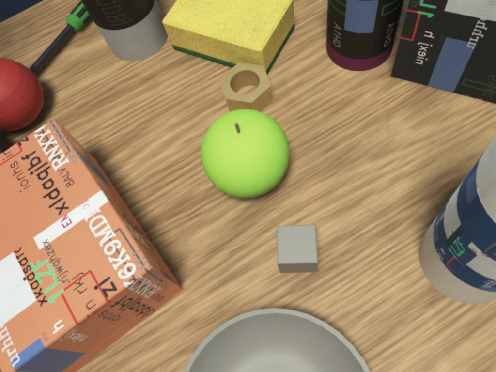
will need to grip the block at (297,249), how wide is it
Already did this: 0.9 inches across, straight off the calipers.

0.9 inches

